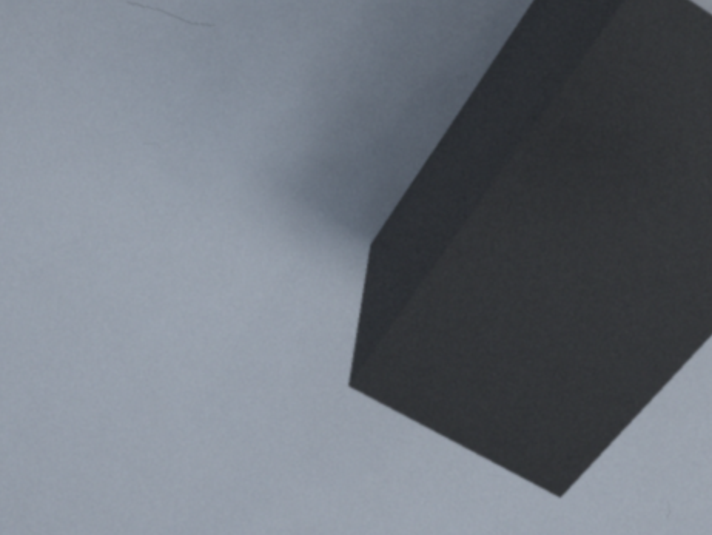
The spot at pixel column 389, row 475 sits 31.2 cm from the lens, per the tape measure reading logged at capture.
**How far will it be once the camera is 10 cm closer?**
21.2 cm

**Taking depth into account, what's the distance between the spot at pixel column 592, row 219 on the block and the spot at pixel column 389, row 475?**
Around 16.5 cm

